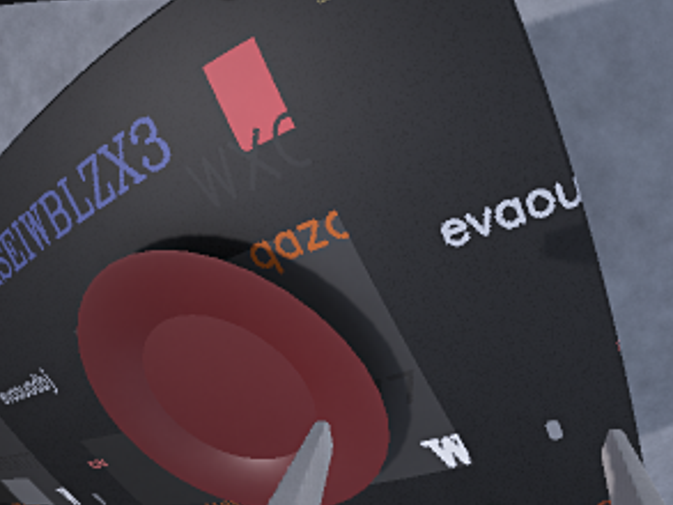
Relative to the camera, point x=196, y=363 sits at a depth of 9.7 inches.
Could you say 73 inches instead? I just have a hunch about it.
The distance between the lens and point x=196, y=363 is 9.7 inches.
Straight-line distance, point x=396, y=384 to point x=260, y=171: 4.6 inches.
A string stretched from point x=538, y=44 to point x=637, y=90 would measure 7.9 inches.
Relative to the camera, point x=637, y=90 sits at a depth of 27.6 inches.
